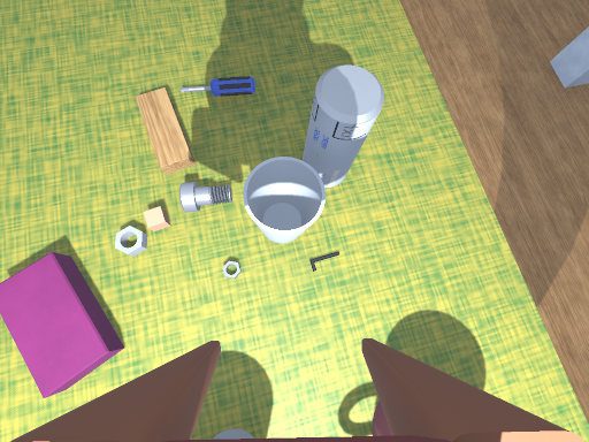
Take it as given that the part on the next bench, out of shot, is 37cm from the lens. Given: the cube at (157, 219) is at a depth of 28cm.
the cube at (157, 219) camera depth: 28cm
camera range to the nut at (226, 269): 28cm
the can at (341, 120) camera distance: 20cm
